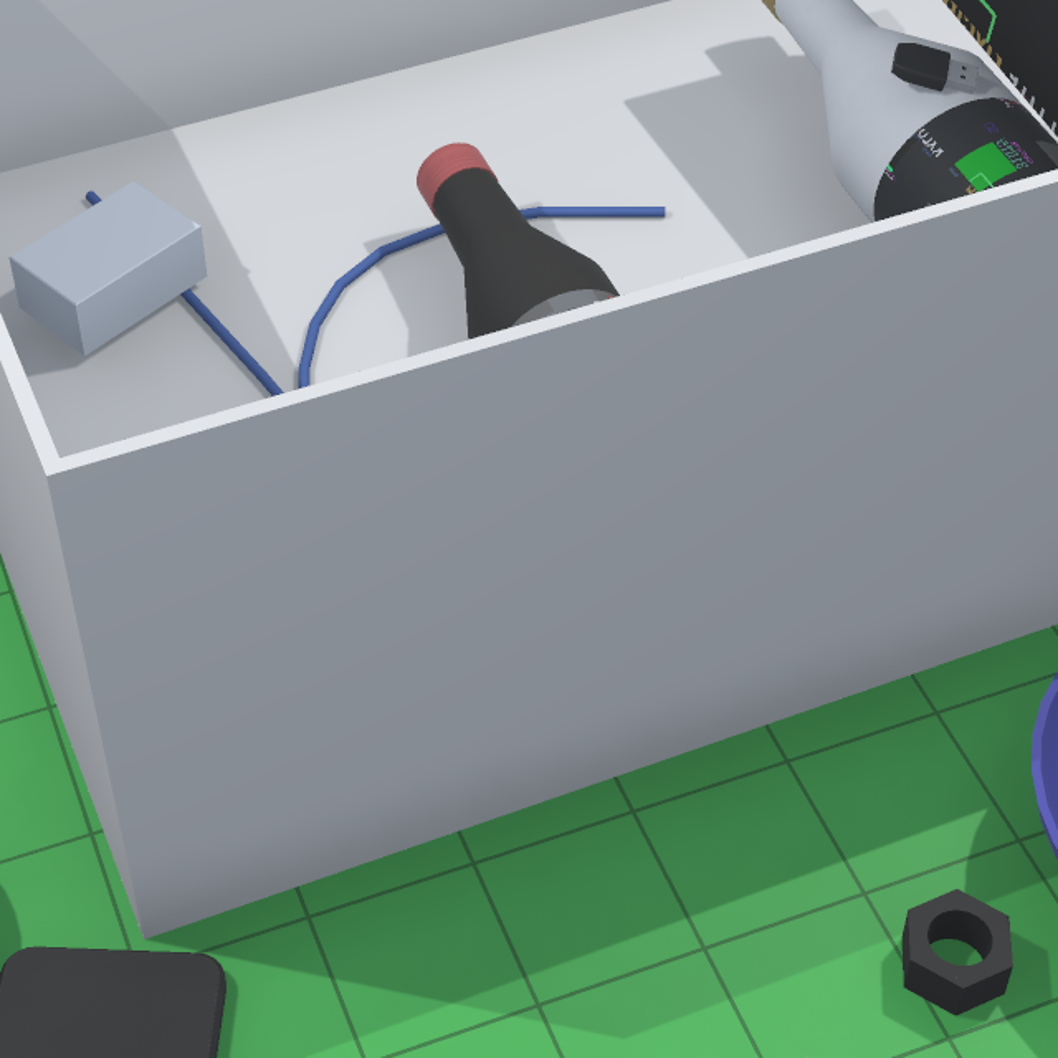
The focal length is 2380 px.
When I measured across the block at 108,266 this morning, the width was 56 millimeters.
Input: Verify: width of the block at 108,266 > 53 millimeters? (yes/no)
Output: Yes.
